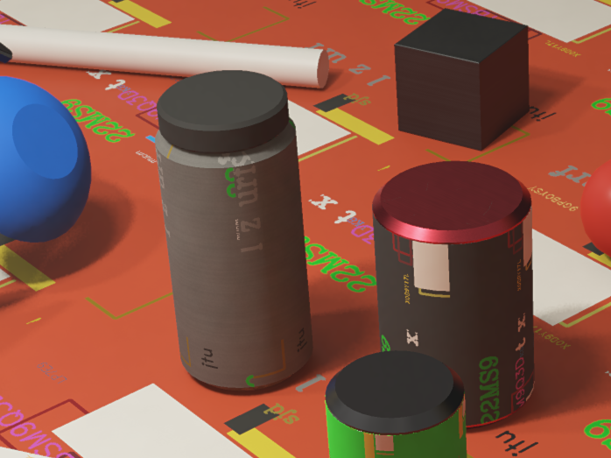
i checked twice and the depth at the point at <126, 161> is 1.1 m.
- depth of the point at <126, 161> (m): 1.1
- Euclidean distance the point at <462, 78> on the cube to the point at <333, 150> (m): 0.082
